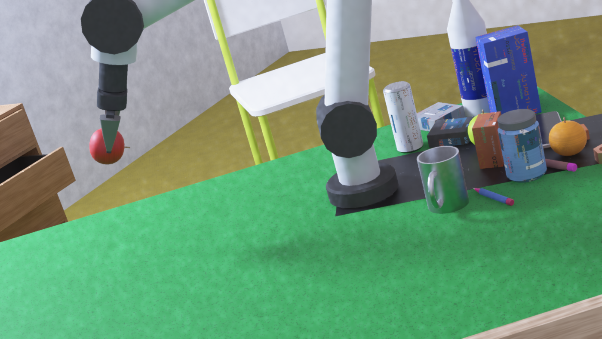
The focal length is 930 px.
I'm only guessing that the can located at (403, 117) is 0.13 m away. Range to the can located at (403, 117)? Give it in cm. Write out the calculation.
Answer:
Real span ≈ 5.1 cm
Opposite edges: (390, 120), (416, 114)
Span in pixels = √((416 − 390)² + (120 − 114)²) = 27 px
Depth = focal length × real span ÷ span in pixels = 930 × 5.1 ÷ 27 = 175.7 cm
